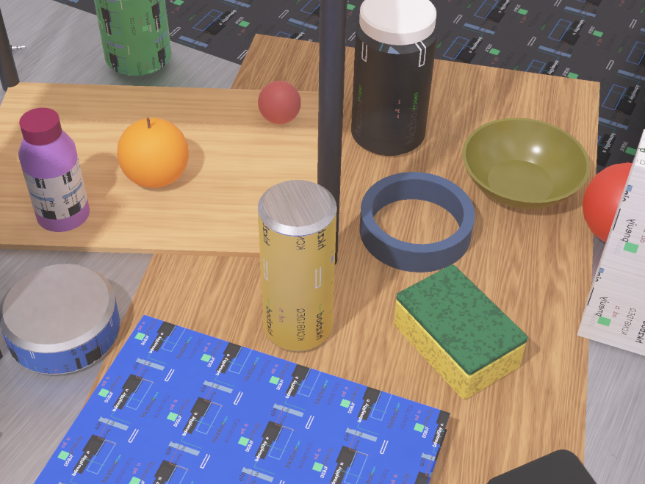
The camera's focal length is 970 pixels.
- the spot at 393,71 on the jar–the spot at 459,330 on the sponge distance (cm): 23.6
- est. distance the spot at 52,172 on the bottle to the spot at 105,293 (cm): 11.1
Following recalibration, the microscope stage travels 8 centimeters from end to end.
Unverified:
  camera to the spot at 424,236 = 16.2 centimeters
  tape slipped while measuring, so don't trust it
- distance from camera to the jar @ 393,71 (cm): 80.5
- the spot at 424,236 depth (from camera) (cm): 81.1
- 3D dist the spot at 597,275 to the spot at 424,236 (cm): 16.6
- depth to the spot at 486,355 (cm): 68.2
